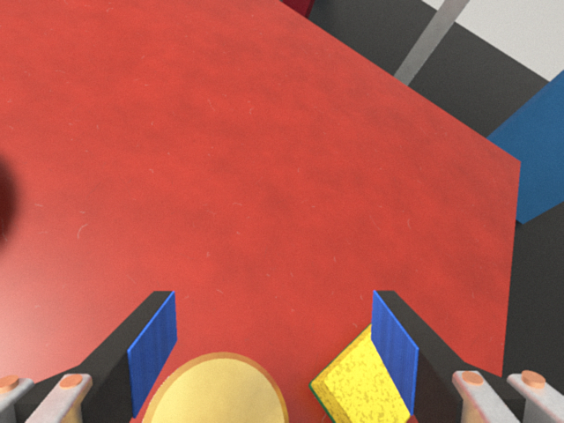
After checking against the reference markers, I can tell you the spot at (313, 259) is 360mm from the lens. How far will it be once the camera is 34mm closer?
326mm
